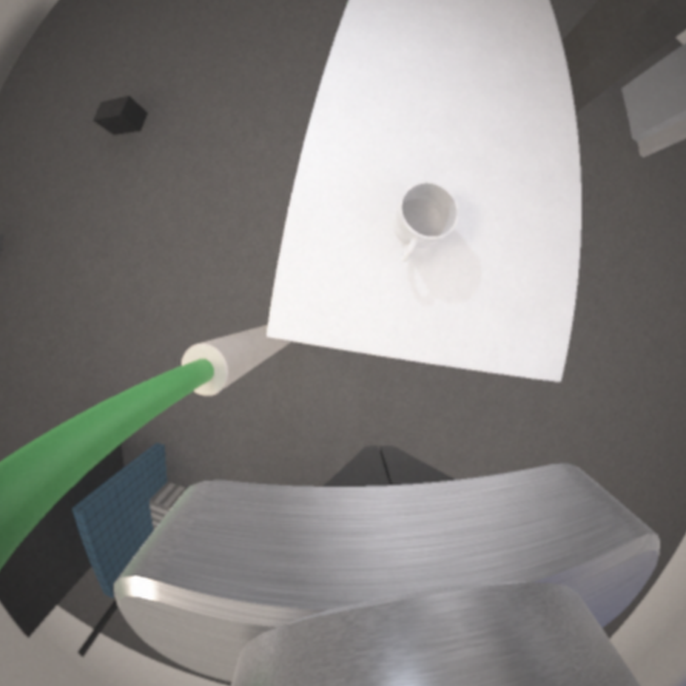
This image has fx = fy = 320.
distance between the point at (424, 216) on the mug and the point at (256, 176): 120.5 cm.
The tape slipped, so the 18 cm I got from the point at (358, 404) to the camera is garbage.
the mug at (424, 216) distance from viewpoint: 48.2 cm.
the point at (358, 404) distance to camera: 149.2 cm.
